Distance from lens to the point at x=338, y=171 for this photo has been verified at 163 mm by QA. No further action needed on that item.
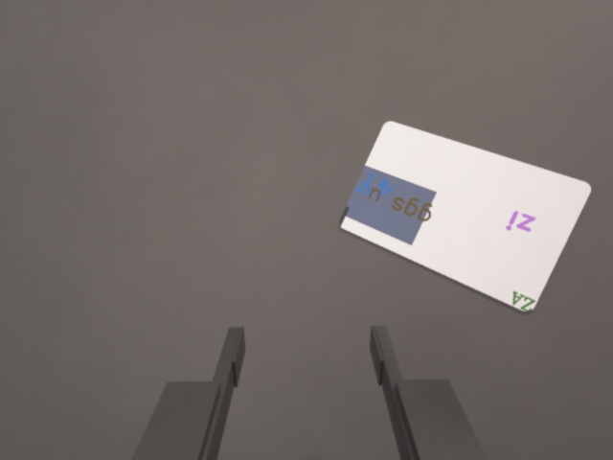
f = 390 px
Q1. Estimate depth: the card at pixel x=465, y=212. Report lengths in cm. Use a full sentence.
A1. In camera coordinates, the card at pixel x=465, y=212 has a depth of 14.1 cm.

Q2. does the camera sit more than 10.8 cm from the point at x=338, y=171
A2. Yes

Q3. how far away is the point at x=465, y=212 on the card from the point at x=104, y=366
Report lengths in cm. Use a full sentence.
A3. The 3D distance between the point at x=465, y=212 on the card and the point at x=104, y=366 comes to 18.3 cm.

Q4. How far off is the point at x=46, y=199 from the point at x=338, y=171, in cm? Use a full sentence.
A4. The direct distance between the point at x=338, y=171 and the point at x=46, y=199 works out to 17.9 cm.

